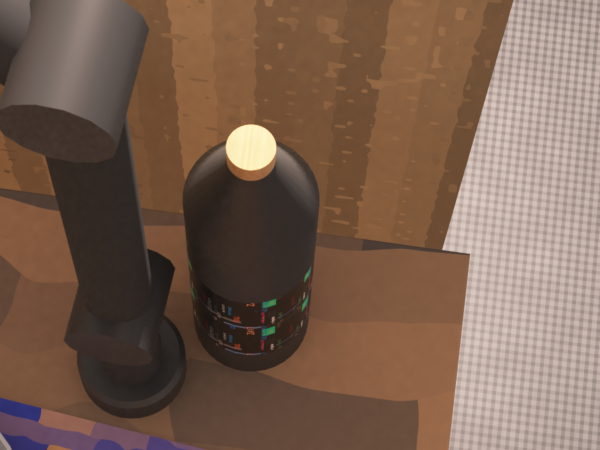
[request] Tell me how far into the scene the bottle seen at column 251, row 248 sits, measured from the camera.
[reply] The bottle seen at column 251, row 248 sits about 1067 millimetres away.
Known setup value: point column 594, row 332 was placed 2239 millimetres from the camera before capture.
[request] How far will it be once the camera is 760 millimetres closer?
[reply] That would be 1479 millimetres.
